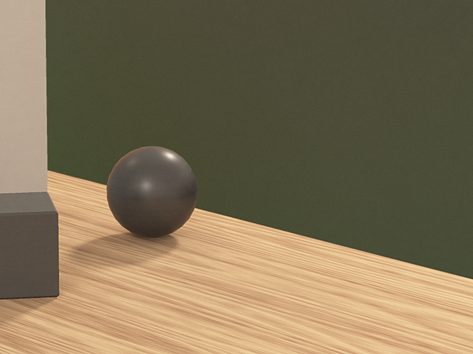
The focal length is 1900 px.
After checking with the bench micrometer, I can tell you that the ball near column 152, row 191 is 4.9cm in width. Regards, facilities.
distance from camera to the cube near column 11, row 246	91.7cm
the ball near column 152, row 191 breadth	4.9cm
